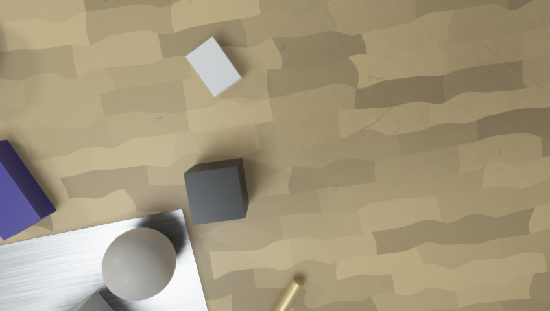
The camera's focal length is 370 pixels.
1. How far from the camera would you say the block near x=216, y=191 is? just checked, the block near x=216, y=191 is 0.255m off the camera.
I'll go with the given 0.255m.
